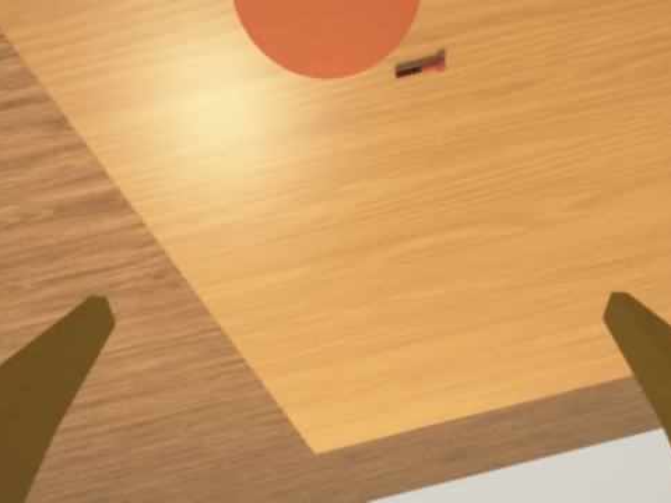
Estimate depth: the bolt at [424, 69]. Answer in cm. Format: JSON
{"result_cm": 26.6}
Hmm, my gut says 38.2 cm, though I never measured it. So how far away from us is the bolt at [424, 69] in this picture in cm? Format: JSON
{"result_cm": 26.6}
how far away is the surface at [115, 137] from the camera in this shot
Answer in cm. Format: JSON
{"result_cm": 28.2}
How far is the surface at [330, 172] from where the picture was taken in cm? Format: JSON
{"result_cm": 32}
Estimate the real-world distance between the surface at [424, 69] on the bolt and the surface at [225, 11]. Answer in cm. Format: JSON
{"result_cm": 10.6}
